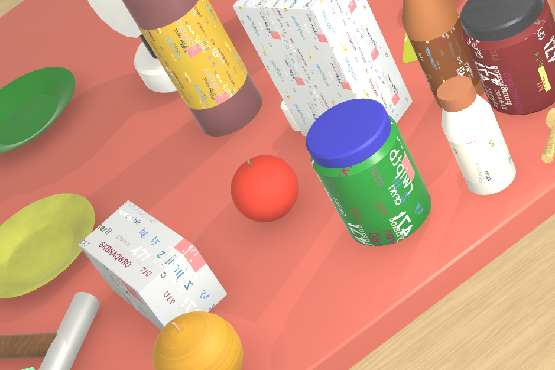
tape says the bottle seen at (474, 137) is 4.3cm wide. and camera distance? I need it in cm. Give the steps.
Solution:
Real span ≈ 4.3 cm (your figure)
Opposite edges: (450, 145), (498, 125)
Span in pixels = √((498 - 450)² + (145 - 125)²) = 52 px
Focal length ≈ 1160 px
Depth = focal length · real span / span in pixels = 1160 · 4.3 / 52 = 95.9 cm
